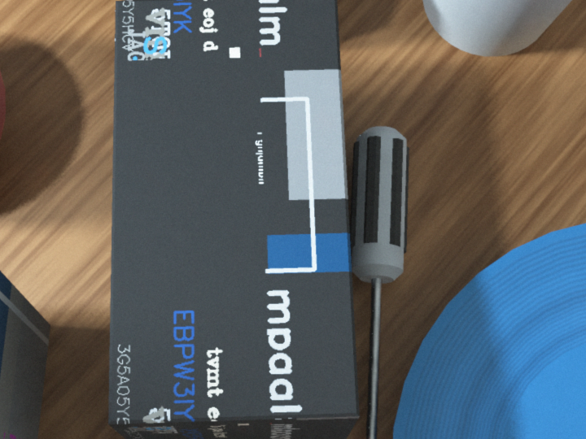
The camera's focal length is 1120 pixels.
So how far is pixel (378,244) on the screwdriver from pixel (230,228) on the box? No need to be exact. Measured in 3D, the distance from pixel (378,244) on the screwdriver to pixel (230,228) on the box is 0.08 m.
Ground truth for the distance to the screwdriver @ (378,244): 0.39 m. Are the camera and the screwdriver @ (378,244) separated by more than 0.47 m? no
